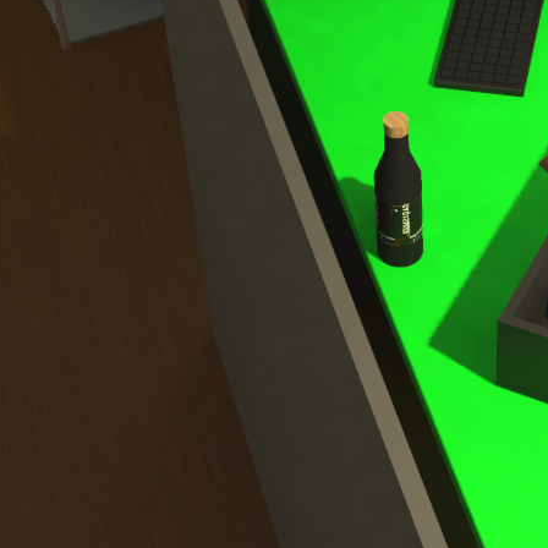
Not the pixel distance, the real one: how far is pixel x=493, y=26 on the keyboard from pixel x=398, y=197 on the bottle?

1.6 ft.

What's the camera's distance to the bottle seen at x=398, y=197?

7.2 ft.

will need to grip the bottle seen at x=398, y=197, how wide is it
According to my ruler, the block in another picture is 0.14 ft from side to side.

0.2 ft.

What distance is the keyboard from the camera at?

8.5 ft.

